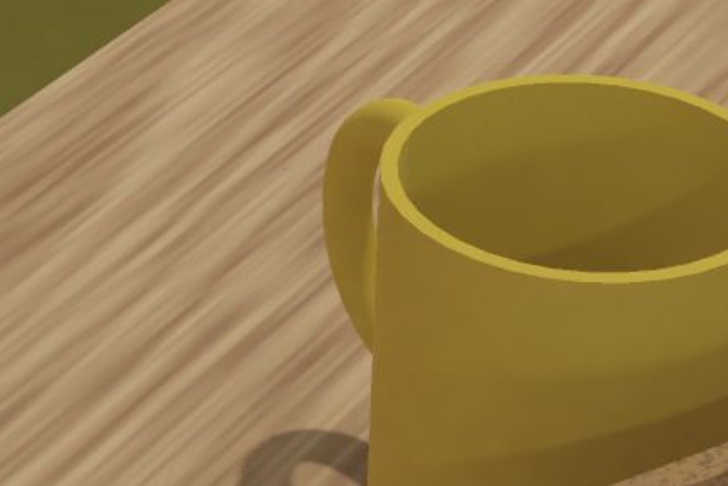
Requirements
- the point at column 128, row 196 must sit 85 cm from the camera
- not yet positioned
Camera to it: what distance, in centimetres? Its depth is about 64 cm.
